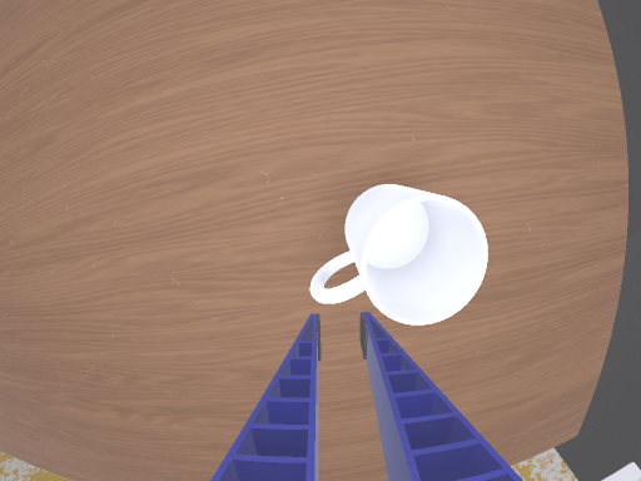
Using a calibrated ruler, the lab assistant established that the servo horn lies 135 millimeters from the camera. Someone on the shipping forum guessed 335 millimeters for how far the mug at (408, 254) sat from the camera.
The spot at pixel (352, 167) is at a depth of 264 millimeters.
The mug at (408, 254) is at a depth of 277 millimeters.
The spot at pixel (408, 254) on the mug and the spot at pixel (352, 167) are 91 millimeters apart.
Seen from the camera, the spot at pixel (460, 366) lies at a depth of 311 millimeters.
